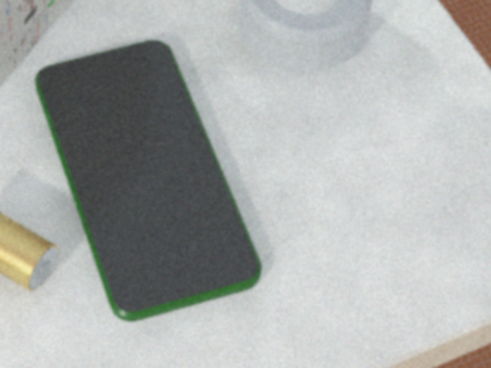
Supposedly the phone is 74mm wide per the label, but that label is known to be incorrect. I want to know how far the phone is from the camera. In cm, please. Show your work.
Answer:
Physical span ≈ 7.7 cm
Edges: (75, 202), (215, 154)
Span in the image = sqrt((215 - 75)^2 + (202 - 154)^2) = 148 px
Focal length ≈ 1410 px
Distance = focal length * physical span / span in the image = 1410 * 7.7 / 148 = 73.4 cm
